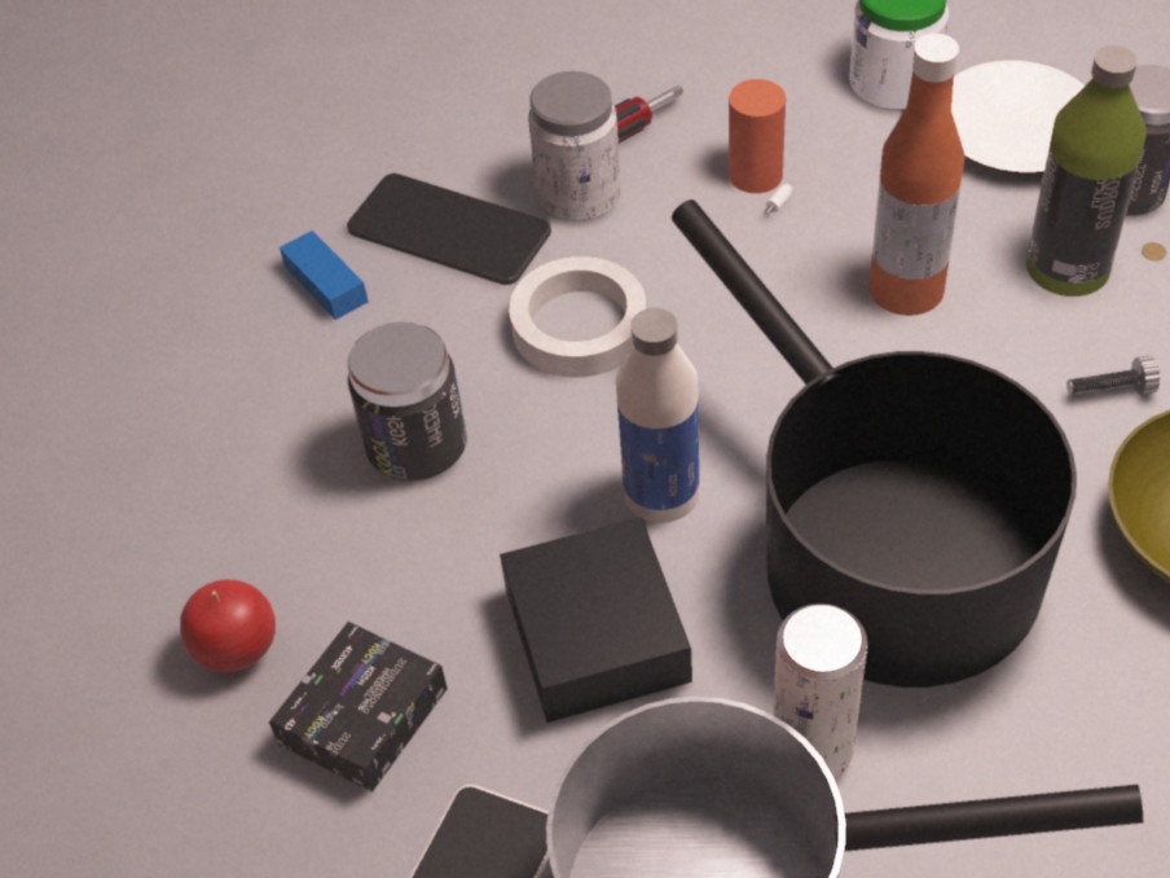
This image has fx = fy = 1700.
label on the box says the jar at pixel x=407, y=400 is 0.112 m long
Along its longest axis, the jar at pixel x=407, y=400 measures 0.112 m.
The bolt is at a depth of 1.271 m.
